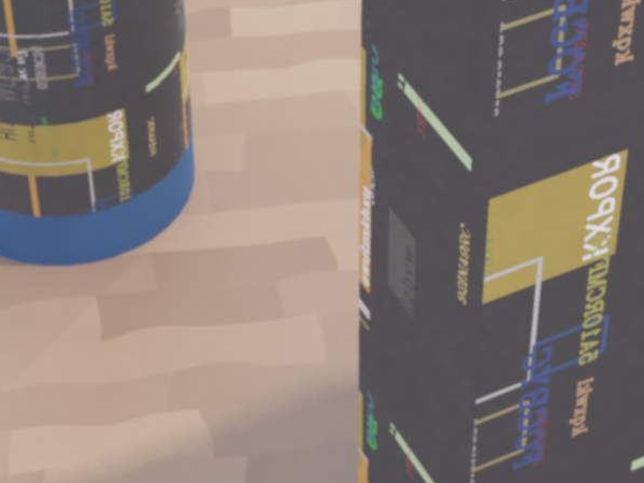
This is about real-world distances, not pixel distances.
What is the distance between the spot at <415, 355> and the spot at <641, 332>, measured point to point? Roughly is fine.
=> Straight line: 0.04 m.
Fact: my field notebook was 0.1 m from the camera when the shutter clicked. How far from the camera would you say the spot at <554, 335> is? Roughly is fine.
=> 0.32 m from the camera.
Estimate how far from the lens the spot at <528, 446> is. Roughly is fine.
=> Depth: 0.34 m.
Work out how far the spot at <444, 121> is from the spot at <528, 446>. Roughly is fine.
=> That's roughly 0.07 m.
